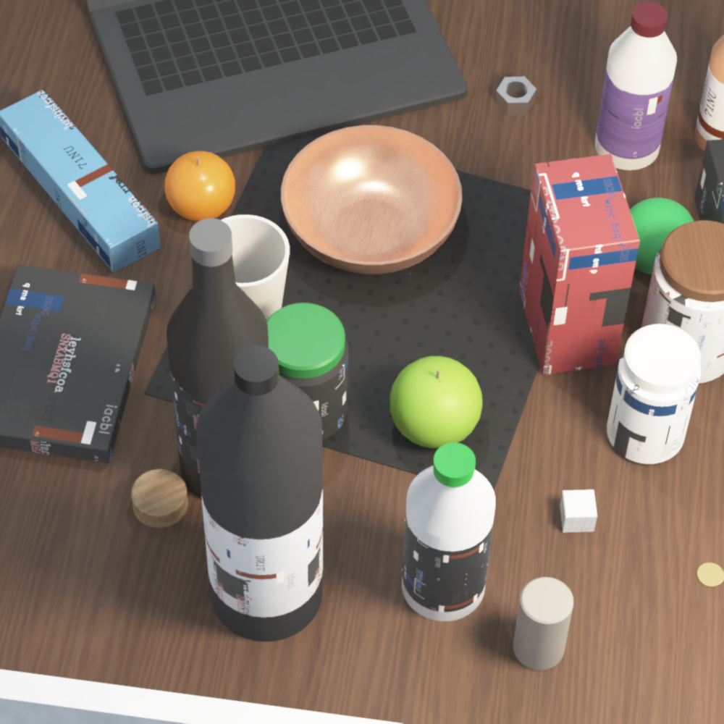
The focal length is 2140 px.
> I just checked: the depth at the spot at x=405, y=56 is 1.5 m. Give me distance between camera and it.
1.5 m
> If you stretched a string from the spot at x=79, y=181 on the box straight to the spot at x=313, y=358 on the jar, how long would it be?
About 0.25 m
